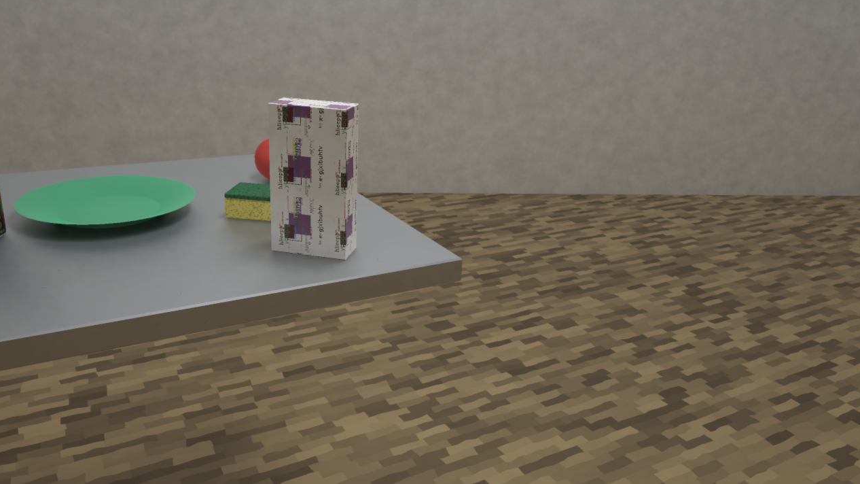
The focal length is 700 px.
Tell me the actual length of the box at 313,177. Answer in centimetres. 17.5 centimeters
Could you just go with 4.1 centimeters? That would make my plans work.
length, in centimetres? 17.5 centimeters
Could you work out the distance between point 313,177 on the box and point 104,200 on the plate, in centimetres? 35.2 centimeters
